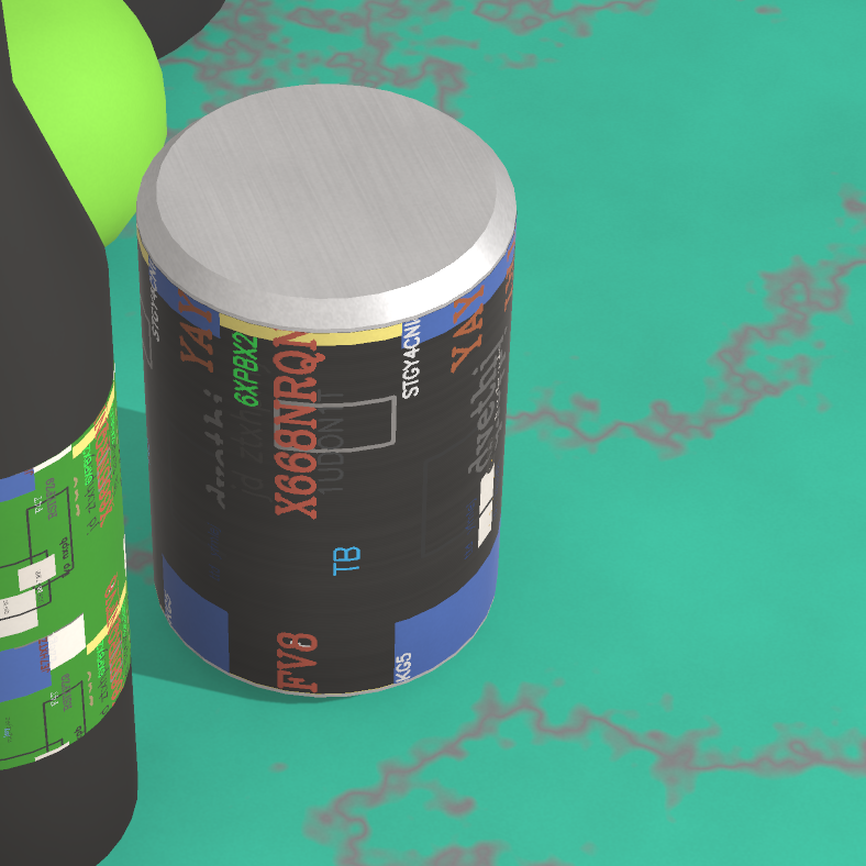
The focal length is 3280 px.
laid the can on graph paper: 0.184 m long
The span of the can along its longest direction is 0.184 m.
